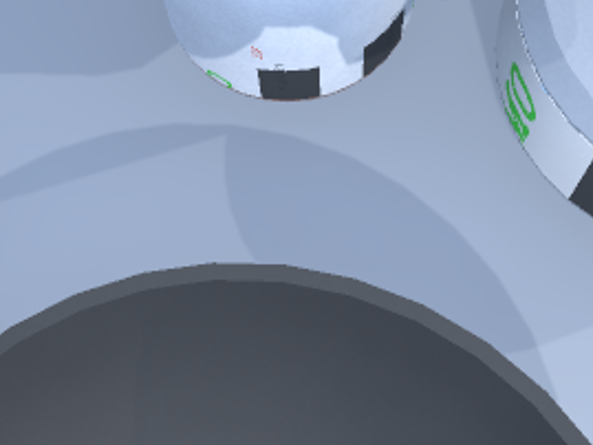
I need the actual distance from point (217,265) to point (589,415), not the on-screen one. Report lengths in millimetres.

80 mm

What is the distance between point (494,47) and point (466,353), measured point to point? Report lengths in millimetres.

83 mm

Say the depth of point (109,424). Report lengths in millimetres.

198 mm

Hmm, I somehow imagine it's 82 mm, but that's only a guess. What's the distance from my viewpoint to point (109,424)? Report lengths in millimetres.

198 mm

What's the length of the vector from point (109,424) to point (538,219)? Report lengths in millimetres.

94 mm

